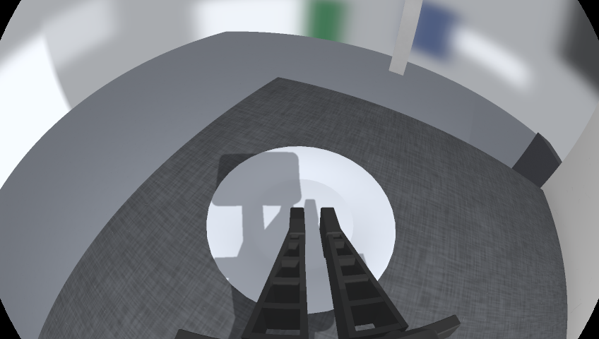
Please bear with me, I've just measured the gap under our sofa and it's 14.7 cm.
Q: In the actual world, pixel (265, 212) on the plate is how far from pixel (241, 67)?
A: about 262.7 cm
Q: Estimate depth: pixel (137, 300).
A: about 11.1 cm
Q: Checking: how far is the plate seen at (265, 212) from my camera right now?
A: about 18.3 cm
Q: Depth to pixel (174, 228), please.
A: about 16.6 cm
